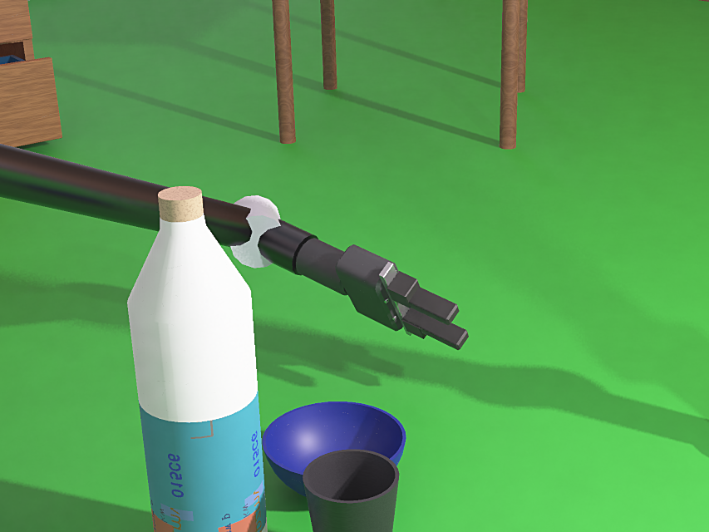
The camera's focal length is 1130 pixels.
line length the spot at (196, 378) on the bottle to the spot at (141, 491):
253 millimetres
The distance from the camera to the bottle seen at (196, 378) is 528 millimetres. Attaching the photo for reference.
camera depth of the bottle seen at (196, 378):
528 millimetres
